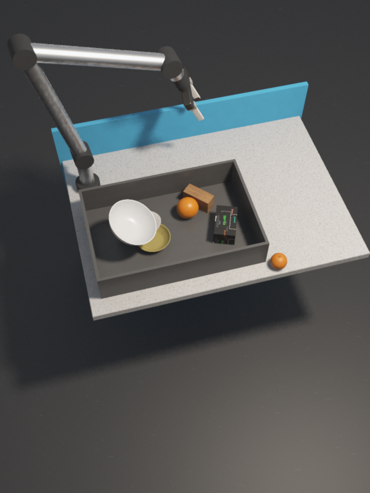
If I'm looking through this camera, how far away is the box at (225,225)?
217 centimetres
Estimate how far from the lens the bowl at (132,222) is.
214 centimetres
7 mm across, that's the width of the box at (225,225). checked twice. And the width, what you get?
Roughly 7 centimetres. The 7 mm figure must have the wrong number or unit.
